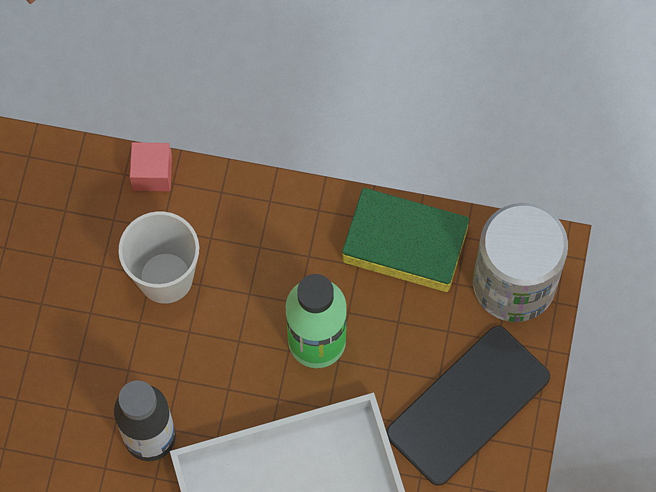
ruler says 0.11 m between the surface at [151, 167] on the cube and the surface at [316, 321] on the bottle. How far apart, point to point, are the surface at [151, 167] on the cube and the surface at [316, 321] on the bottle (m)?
0.11 m.

